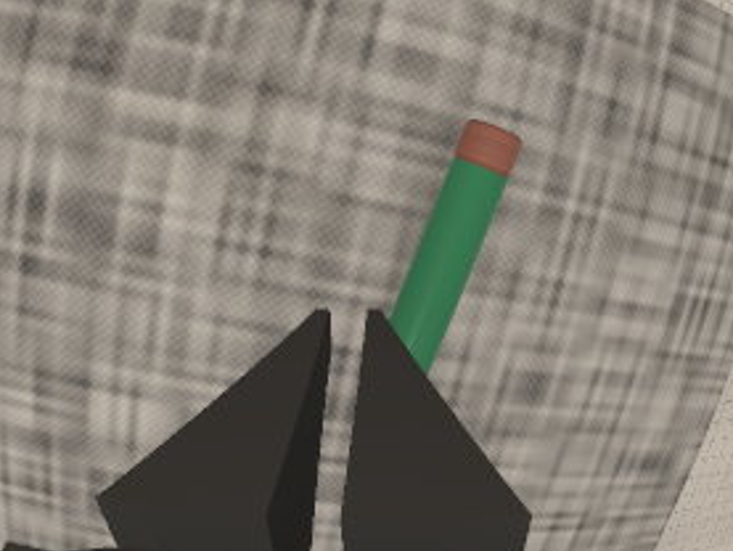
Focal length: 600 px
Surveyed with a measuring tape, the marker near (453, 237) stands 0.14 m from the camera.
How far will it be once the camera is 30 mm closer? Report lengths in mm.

110 mm

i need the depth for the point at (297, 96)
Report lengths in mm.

Approx. 140 mm

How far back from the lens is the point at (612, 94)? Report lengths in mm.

Approx. 152 mm

